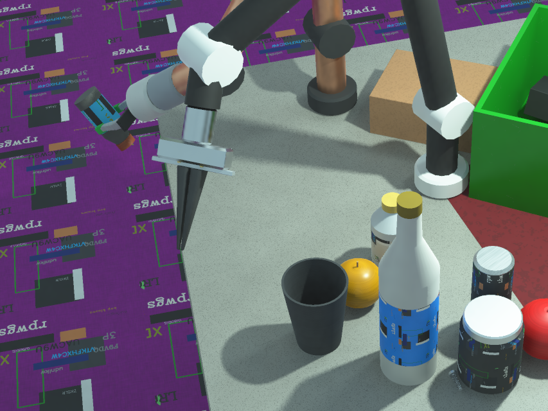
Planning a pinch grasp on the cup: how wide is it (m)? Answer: 0.08
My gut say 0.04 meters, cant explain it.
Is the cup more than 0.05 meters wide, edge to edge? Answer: Yes
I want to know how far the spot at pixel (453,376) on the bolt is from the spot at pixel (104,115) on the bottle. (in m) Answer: 0.69
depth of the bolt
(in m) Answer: 1.51
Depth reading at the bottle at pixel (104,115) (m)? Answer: 1.82
